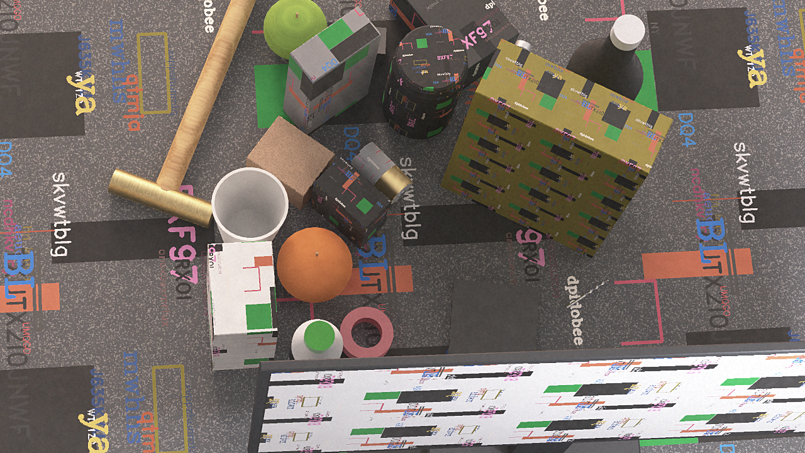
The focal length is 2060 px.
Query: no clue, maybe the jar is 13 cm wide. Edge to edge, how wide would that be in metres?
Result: For the jar, the width is 0.08 m.
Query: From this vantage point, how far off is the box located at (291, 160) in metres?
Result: Seen from the camera, the box located at (291, 160) lies at a depth of 2.13 m.
